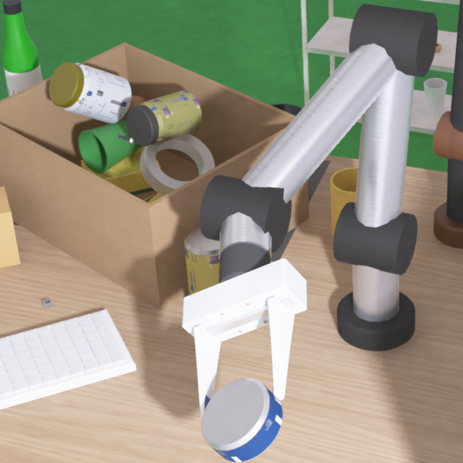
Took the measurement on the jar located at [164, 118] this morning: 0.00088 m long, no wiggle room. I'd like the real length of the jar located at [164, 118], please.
Roughly 0.11 m. The 0.00088 m figure must have the wrong number or unit.

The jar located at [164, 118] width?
0.06 m

